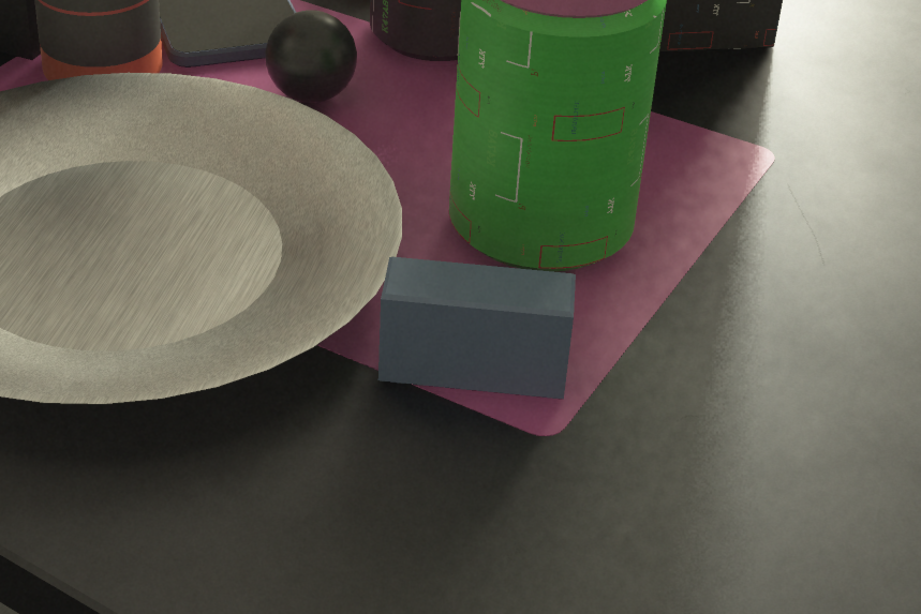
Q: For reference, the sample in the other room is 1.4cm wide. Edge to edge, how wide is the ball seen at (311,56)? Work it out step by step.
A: Distance from the camera ≈ 75.4 cm
Edges: (265, 56), (356, 56)
Size in pixels = 356 - 265 = 91 px
Focal length ≈ 1640 px
Actual size = distance from the camera · size in pixels / focal length = 75.4 · 91 / 1640 = 4.2 cm
